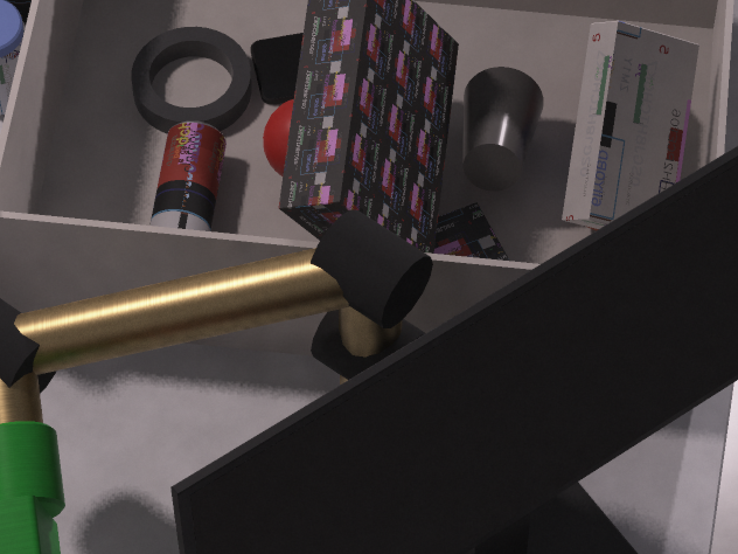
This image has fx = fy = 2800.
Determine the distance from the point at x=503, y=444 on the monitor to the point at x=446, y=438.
approx 0.08 meters

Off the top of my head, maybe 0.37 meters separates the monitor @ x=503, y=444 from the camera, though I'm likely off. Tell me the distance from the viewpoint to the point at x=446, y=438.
Its depth is about 1.99 meters.

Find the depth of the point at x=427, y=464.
Its depth is about 2.01 meters.

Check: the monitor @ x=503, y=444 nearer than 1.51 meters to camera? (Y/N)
N

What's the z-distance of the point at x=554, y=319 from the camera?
Depth: 1.96 meters.

